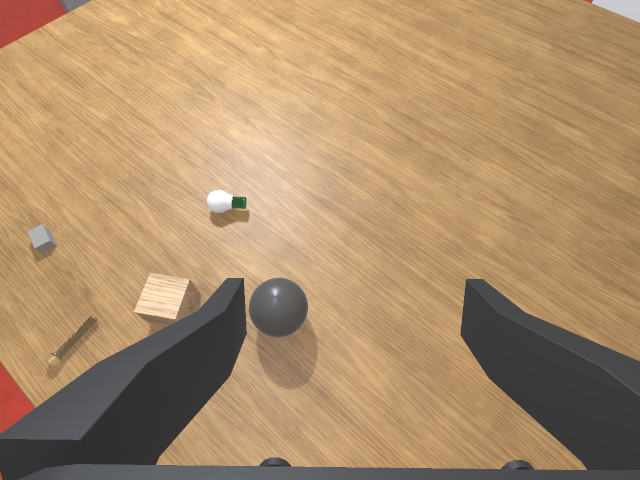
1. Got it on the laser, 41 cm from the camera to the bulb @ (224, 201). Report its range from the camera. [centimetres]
41
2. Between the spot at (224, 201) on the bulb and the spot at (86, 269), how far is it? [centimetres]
15.3
